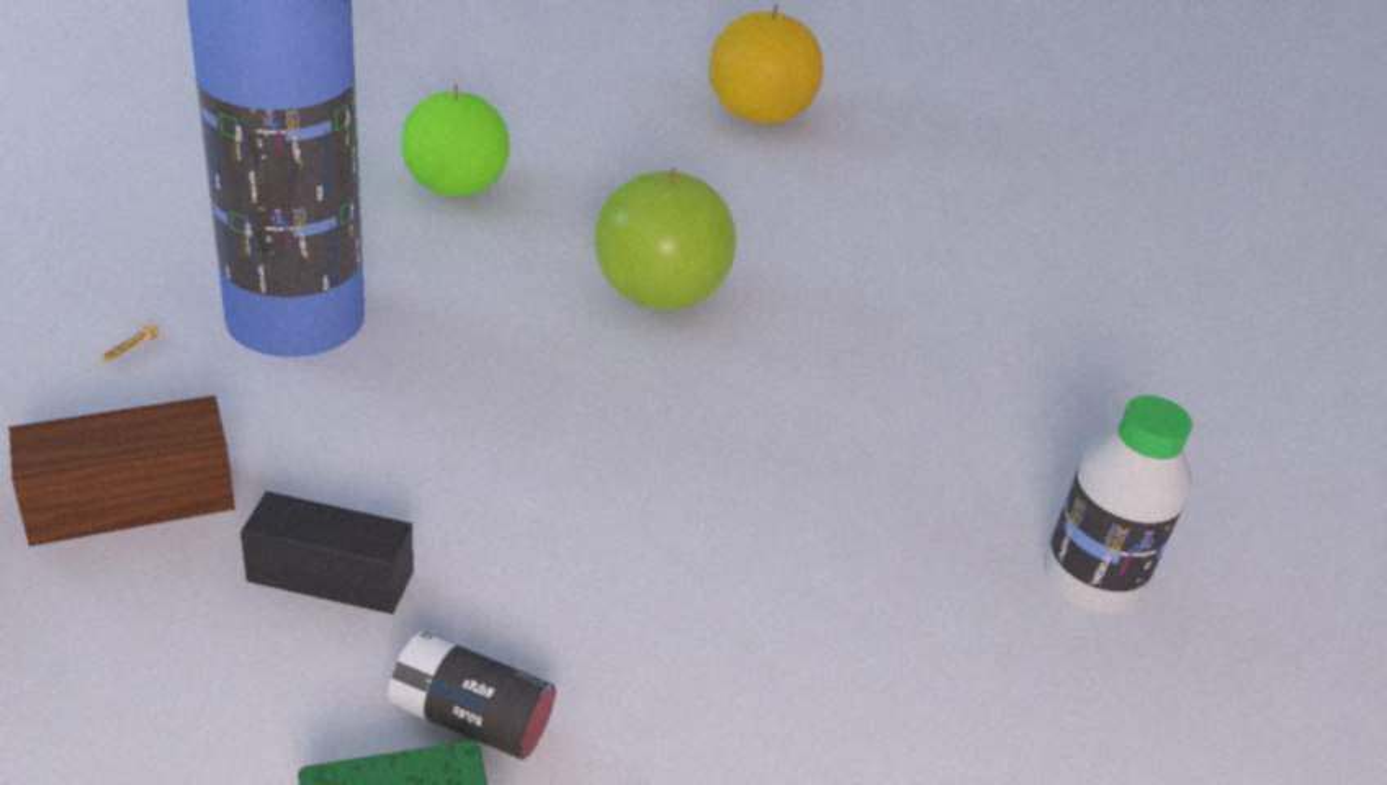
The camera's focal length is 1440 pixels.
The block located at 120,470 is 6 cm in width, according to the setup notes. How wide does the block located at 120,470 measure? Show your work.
Actual span = 6.0 cm (your figure)
There's nothing to calculate: the width is 6.0 cm.
